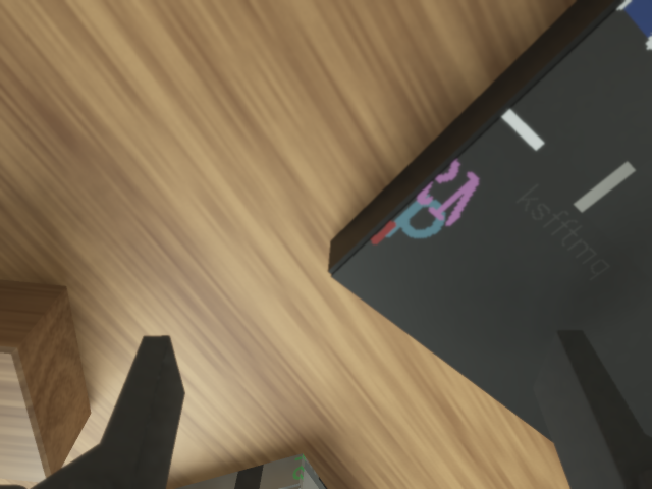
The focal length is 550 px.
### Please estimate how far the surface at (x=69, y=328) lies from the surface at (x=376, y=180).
approx. 3.6 inches

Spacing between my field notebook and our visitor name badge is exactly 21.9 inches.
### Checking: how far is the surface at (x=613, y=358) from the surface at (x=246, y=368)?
approx. 3.7 inches

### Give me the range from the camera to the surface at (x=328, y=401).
approx. 6.4 inches

